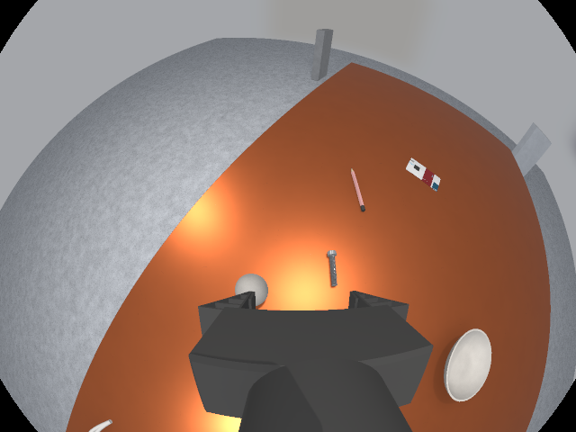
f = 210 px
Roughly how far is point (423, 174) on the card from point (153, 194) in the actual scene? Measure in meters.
1.332 m.
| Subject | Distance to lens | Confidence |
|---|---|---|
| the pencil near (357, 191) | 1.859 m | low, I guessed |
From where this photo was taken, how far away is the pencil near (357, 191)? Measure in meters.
0.333 m.
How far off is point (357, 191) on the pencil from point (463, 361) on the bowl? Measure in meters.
0.348 m.
